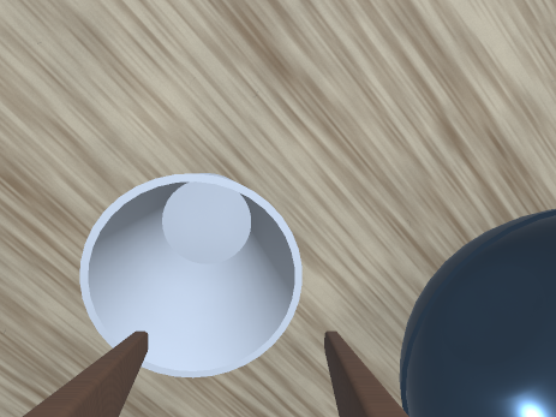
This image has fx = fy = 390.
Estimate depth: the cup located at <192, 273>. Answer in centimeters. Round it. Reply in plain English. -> Close to 23 cm.
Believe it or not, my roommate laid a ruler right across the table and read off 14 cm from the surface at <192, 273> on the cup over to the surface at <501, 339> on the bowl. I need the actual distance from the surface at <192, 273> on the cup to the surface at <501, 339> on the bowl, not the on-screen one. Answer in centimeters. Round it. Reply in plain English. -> Straight line: 14 cm.
